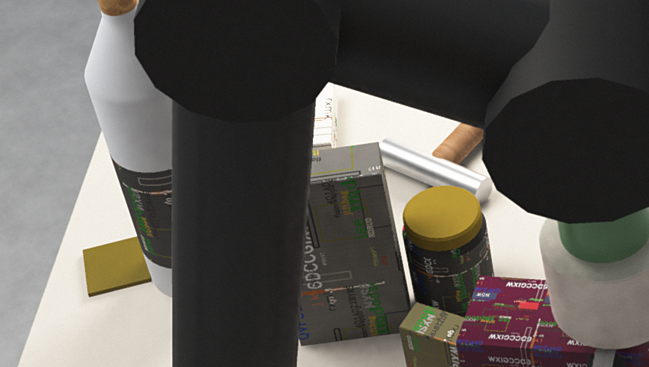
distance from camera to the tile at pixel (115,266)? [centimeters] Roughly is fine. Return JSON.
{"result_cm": 164}
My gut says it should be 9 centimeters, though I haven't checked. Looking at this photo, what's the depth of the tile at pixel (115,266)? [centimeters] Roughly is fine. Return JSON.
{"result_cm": 164}
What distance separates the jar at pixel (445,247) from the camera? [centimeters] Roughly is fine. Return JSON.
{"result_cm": 147}
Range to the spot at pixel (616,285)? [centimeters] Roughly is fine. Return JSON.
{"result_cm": 109}
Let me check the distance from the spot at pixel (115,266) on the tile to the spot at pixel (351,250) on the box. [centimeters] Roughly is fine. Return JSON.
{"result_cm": 27}
